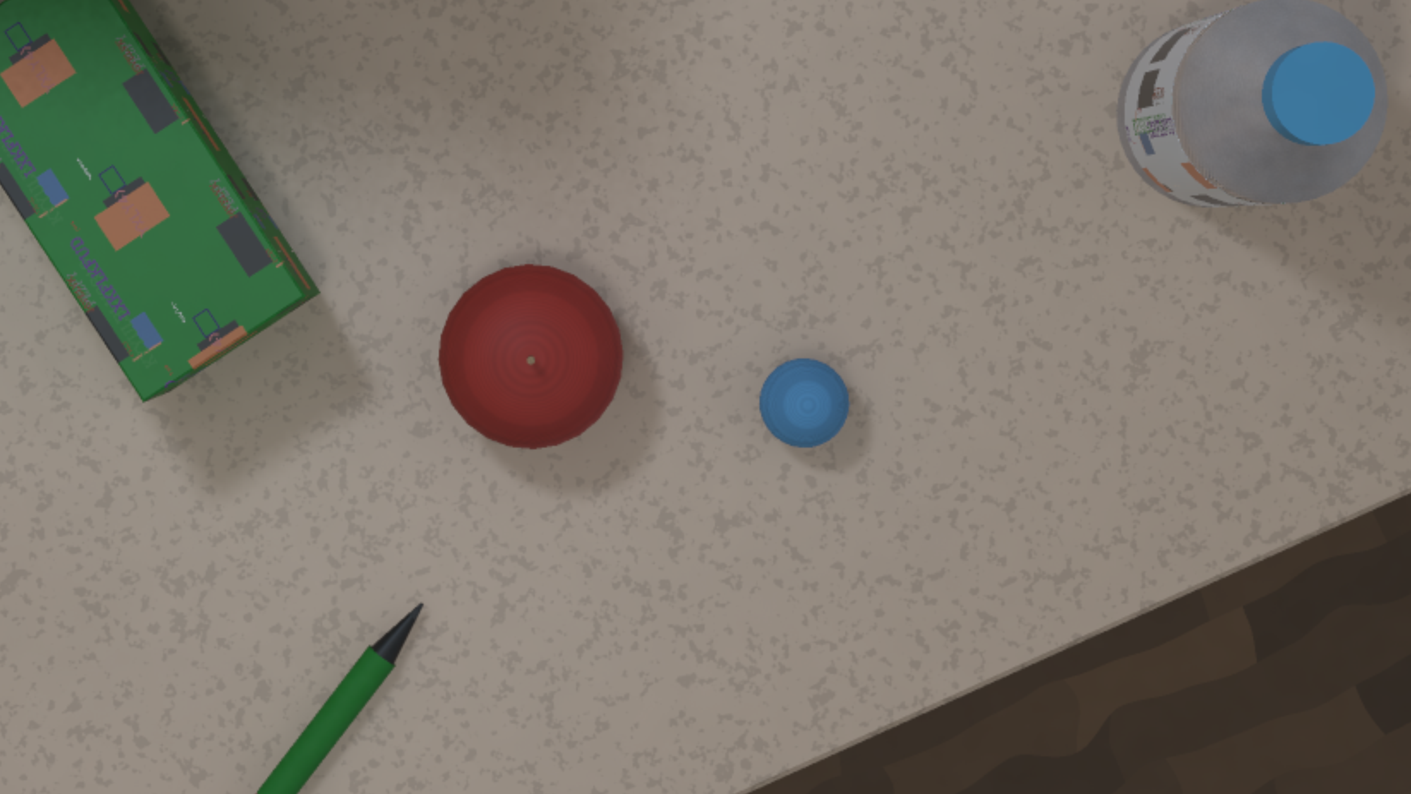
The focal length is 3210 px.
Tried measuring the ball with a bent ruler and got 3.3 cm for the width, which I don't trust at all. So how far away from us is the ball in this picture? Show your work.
Physical size: about 2.9 cm
Endpoints: (760, 403), (847, 403)
Size in the image = 847 - 760 = 87 px
Depth = focal length * physical size / size in the image = 3210 * 2.9 / 87 = 107.0 cm
